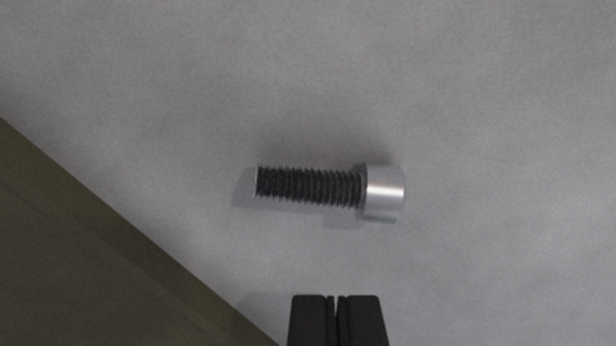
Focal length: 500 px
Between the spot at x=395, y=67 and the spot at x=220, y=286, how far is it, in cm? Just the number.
9.4
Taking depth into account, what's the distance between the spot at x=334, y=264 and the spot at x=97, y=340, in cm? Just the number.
9.3
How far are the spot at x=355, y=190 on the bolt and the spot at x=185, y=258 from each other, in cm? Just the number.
6.4
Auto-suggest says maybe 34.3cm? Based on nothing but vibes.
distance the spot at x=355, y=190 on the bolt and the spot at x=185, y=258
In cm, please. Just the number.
6.4
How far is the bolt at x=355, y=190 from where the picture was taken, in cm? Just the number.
12.3
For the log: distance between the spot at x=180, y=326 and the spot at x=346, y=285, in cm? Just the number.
6
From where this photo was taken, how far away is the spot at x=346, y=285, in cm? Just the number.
16.5
